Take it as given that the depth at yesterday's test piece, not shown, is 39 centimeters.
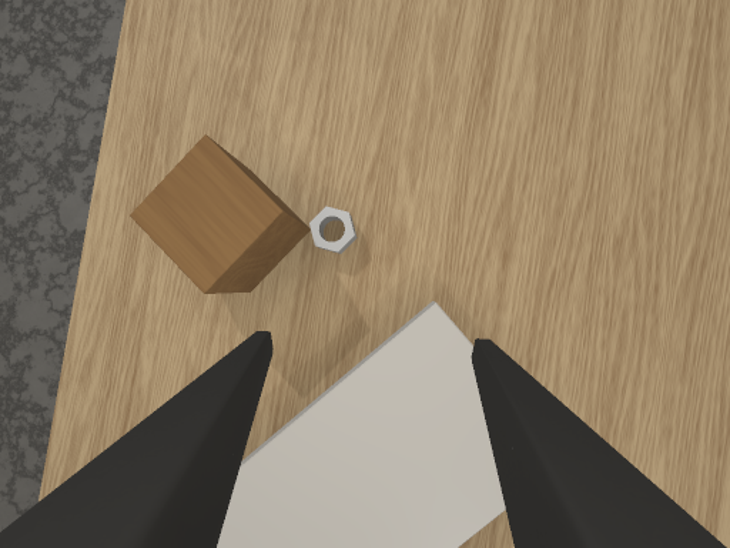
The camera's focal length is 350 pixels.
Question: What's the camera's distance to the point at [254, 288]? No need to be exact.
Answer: 24 centimeters

